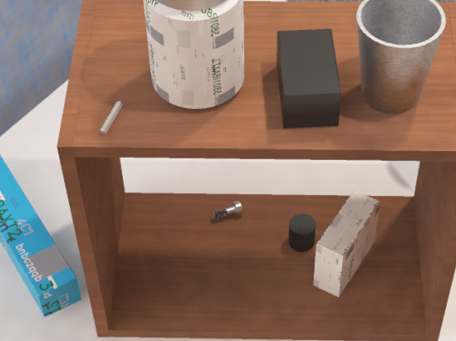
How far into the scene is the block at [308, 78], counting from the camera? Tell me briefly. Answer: Close to 85.4 cm.
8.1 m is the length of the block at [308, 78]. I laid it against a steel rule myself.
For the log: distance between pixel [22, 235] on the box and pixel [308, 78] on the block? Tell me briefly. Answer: Roughly 40.1 cm in a straight line.
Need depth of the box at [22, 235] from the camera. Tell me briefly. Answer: Its depth is about 111.8 cm.
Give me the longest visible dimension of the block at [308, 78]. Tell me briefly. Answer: That 8.1 m doesn't fit this picture. I'd estimate 8.1 cm.
